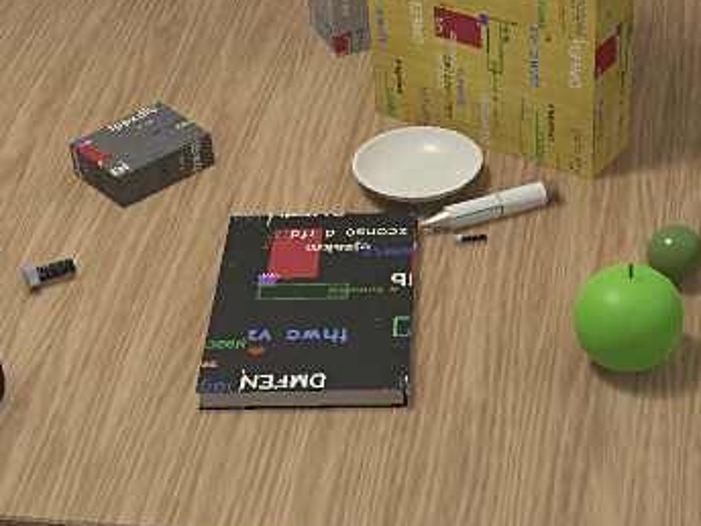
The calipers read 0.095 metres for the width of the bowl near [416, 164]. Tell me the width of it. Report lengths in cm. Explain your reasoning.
Physical span = 9.5 cm (from the question)
No estimate is needed, so the answer is 9.5 cm.
